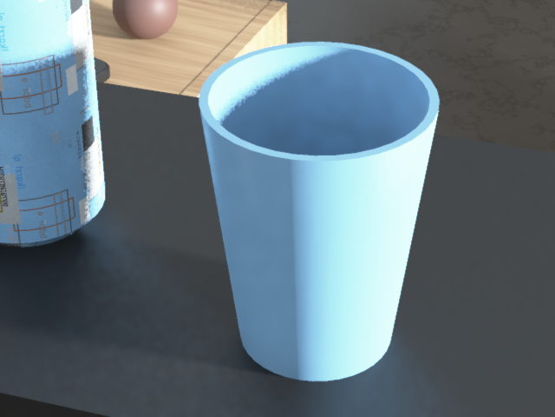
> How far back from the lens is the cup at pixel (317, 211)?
0.43m
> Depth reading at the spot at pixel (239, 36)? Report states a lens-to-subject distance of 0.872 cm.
I think there's been a mix-up: it looks like 0.872m, not 0.872 cm.
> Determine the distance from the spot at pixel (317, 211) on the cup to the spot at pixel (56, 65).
0.127m
